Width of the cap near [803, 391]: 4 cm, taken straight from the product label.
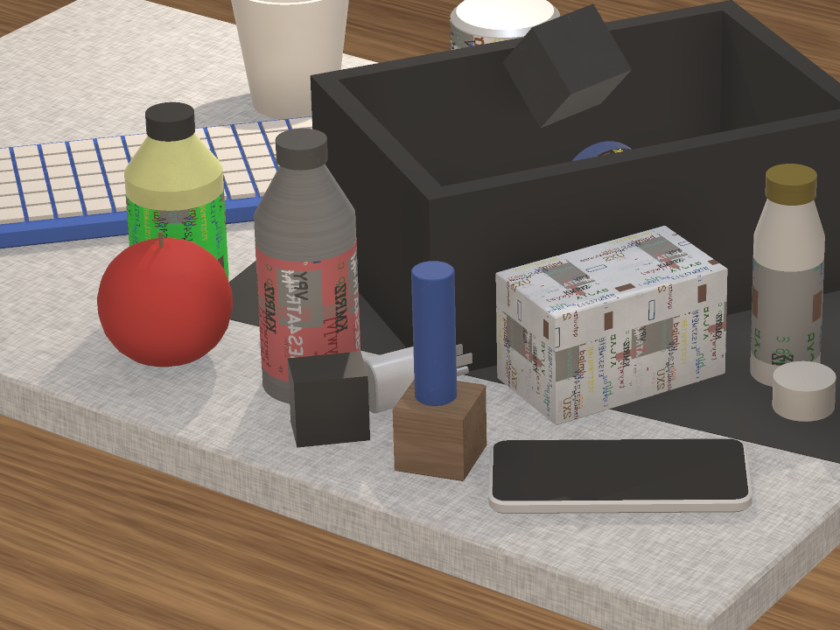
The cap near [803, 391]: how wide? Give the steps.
True span = 4.0 cm (from the question)
There's nothing to calculate: the width is 4.0 cm.
